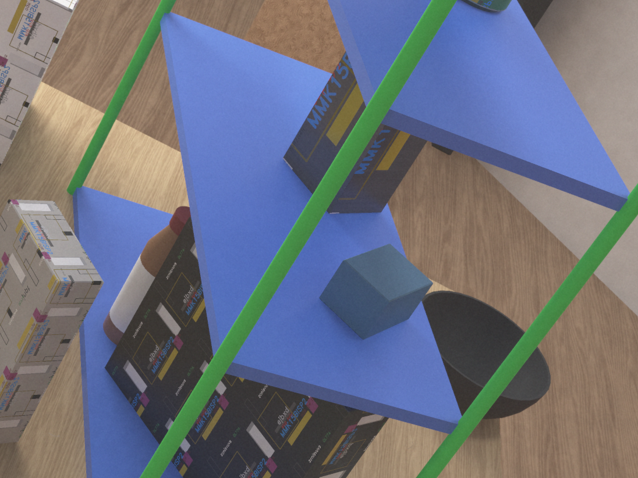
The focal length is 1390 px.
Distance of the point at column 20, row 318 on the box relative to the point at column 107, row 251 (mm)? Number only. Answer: 314
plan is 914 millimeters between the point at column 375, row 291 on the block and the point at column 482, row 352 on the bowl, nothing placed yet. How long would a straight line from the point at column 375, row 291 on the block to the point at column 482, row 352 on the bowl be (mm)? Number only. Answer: 513
